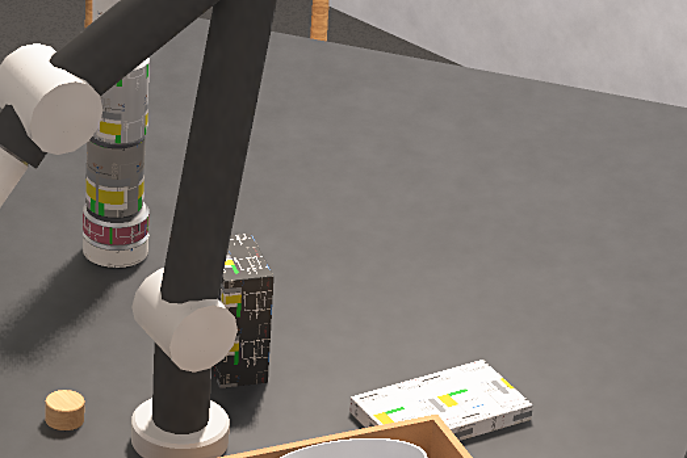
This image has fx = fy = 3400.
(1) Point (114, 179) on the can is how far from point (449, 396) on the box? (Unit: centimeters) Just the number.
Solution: 53
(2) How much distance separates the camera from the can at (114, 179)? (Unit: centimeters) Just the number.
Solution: 429
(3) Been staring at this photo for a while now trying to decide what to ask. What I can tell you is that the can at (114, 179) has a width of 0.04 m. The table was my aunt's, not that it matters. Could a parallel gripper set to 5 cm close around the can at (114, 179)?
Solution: yes
